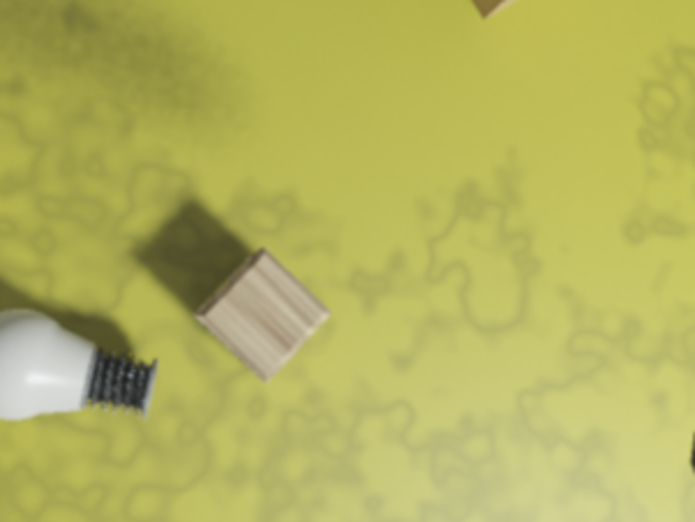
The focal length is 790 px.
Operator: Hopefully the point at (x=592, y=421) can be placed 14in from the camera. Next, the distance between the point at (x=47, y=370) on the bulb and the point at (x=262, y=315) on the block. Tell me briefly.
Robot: About 1.8in.
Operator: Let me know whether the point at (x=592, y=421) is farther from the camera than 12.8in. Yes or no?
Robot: No
